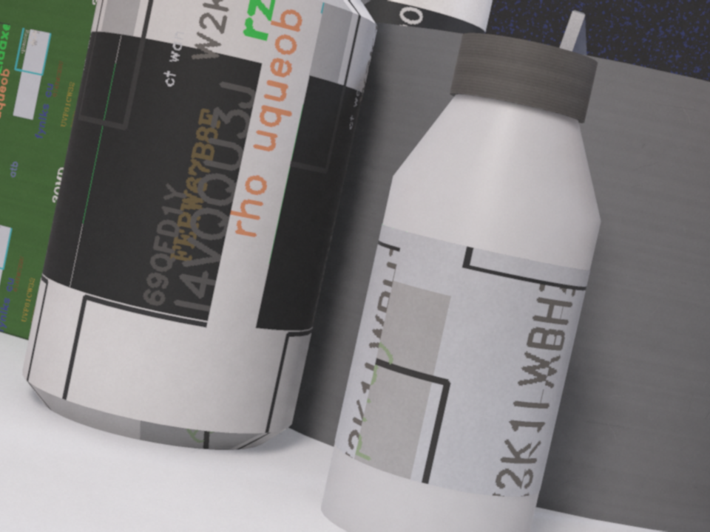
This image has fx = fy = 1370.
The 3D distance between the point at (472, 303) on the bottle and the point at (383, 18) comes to 14.8 inches.
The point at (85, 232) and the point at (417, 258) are 3.6 inches apart.
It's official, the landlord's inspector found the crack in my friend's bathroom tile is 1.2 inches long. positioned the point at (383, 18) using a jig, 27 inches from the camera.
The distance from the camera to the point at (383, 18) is 27 inches.
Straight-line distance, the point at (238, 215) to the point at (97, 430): 2.7 inches.
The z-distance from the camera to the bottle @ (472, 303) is 11.8 inches.
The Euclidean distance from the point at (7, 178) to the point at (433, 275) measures 8.8 inches.
